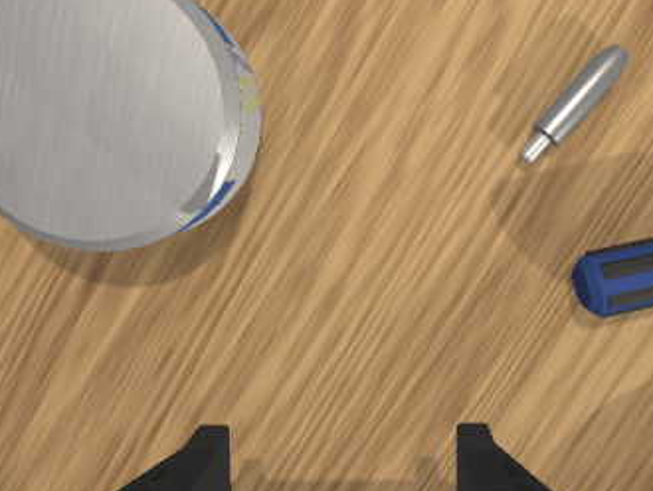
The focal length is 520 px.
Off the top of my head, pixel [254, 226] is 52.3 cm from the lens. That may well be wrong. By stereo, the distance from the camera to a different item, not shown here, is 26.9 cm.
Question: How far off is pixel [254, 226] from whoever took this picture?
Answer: Approximately 19.2 cm.

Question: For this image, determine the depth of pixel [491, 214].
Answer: Approximately 18.2 cm.

